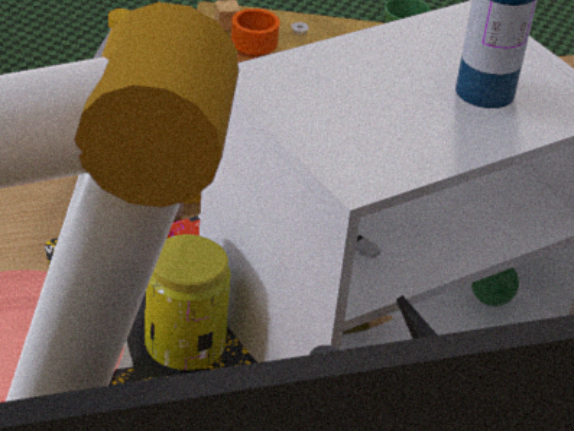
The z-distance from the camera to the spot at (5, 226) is 1625 mm.
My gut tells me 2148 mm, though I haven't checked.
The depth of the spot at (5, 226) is 1625 mm.
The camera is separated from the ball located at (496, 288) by 1528 mm.
